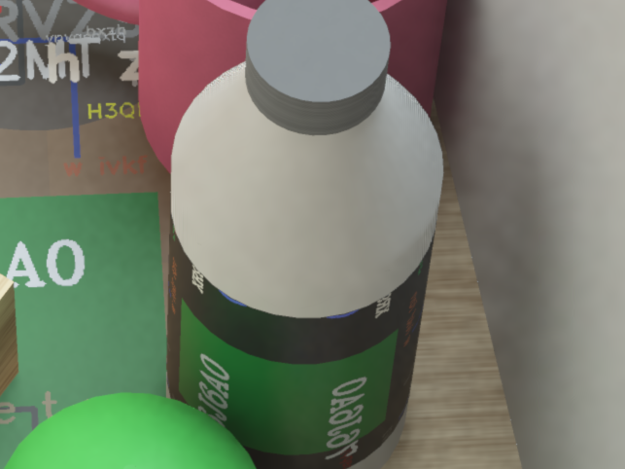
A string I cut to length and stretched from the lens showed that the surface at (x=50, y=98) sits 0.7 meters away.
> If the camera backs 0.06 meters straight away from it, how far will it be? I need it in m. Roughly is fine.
0.76 meters
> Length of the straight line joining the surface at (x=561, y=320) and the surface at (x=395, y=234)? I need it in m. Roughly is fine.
0.04 meters
